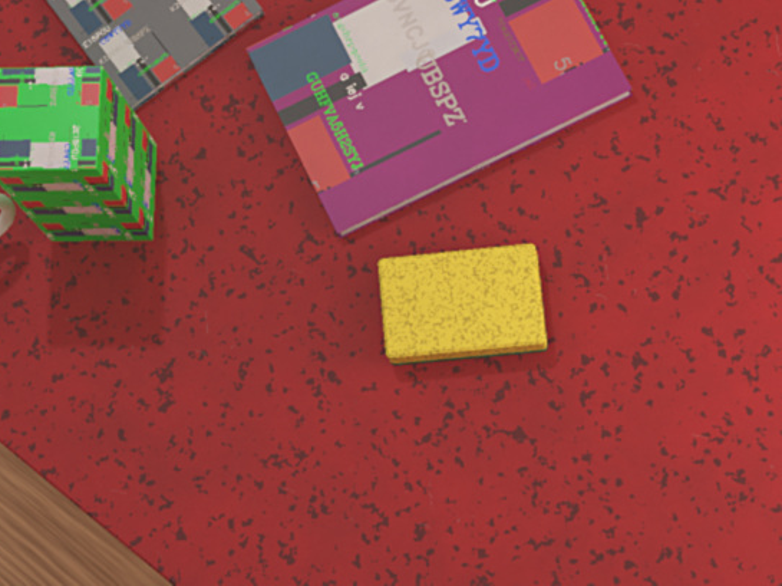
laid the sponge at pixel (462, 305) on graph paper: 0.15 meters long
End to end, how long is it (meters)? 0.15 meters
